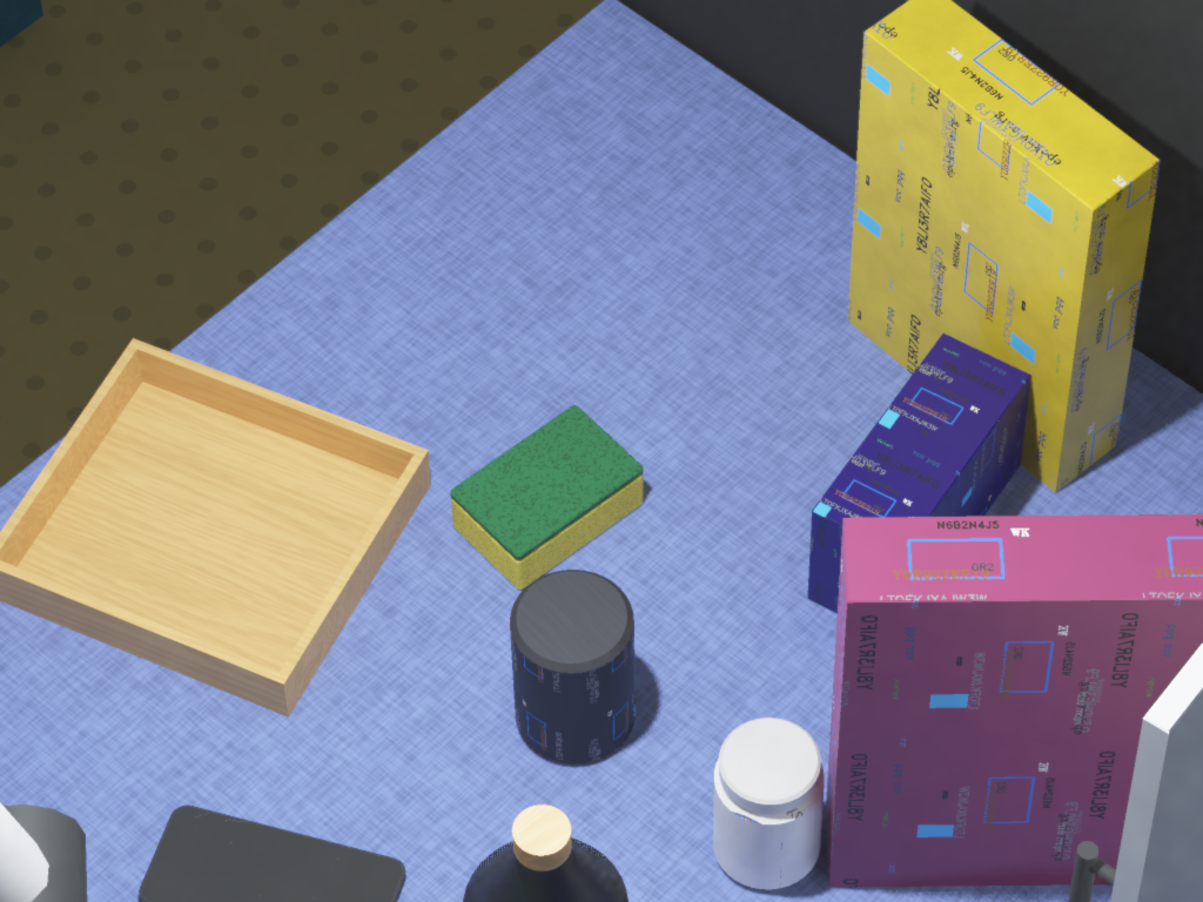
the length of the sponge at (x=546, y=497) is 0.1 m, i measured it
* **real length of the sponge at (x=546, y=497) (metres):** 0.1
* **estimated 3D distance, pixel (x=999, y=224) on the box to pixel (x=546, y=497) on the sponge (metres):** 0.3
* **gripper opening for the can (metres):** 0.06
